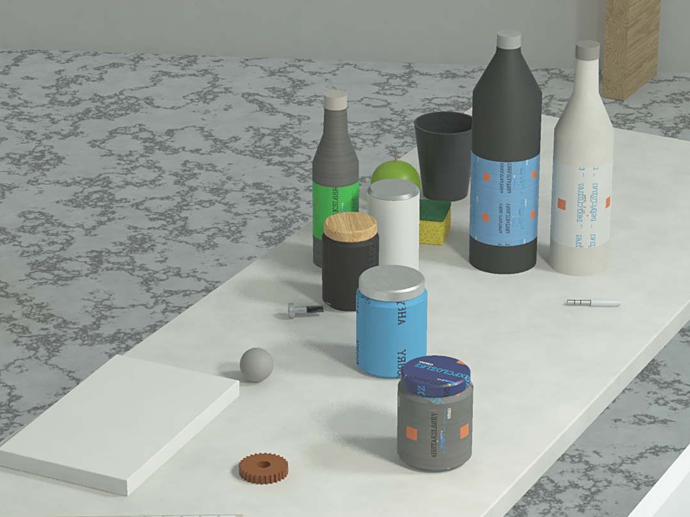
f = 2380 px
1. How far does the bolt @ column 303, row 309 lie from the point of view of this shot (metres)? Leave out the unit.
2.94
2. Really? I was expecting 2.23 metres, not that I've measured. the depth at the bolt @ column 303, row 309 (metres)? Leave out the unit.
2.94
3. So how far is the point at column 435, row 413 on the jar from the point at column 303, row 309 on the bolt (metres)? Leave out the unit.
0.43
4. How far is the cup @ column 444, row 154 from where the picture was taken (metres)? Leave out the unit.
3.25
